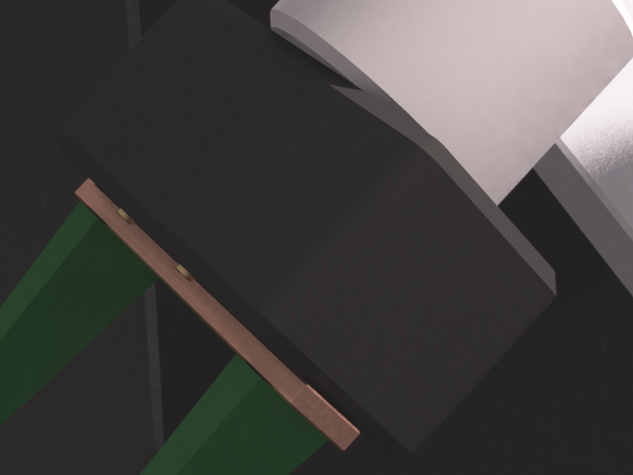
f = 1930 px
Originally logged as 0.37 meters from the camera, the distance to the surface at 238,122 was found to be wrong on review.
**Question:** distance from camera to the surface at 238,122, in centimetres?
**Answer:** 44.6 centimeters

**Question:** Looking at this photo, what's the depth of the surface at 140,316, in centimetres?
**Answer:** 165.2 centimeters

